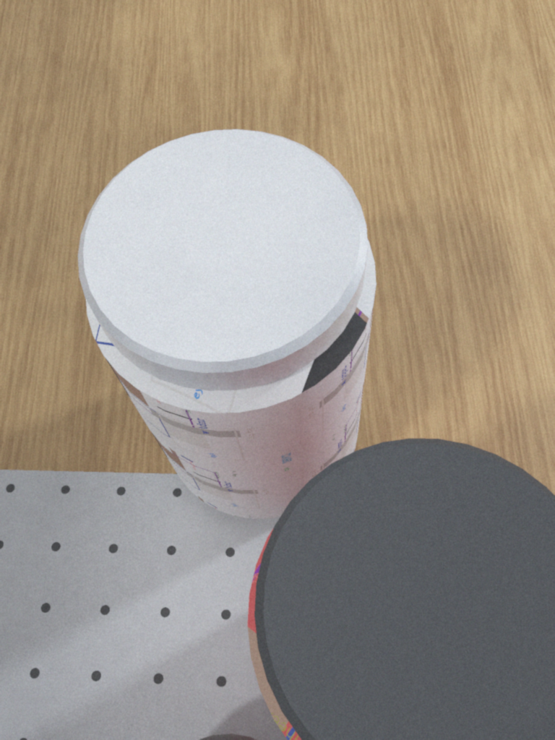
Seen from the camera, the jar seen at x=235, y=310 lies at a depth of 18 cm.
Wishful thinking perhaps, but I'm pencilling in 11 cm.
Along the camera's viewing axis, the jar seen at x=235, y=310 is 18 cm out.
